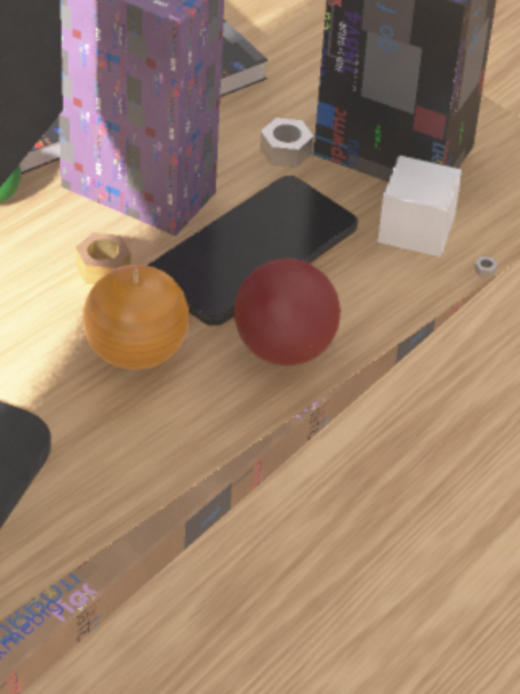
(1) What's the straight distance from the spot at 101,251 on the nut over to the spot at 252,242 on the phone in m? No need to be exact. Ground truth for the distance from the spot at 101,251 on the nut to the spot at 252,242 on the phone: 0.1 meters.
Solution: 0.1 meters
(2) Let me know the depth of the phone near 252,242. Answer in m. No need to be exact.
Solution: 1.3 meters
